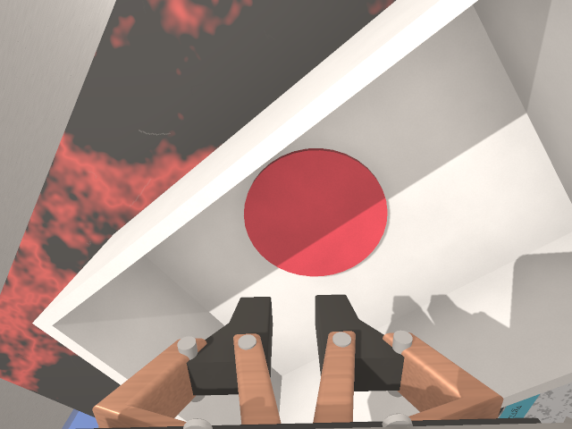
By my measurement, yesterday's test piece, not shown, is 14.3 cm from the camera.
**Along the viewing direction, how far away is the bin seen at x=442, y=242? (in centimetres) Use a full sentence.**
The bin seen at x=442, y=242 has a depth from the camera of 22.9 cm.

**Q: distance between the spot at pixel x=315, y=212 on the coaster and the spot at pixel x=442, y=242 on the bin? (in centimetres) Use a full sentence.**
The straight-line distance between the spot at pixel x=315, y=212 on the coaster and the spot at pixel x=442, y=242 on the bin is 8.5 cm.

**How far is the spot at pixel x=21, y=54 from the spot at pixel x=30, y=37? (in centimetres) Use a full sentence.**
The spot at pixel x=21, y=54 and the spot at pixel x=30, y=37 are 6.4 cm apart.

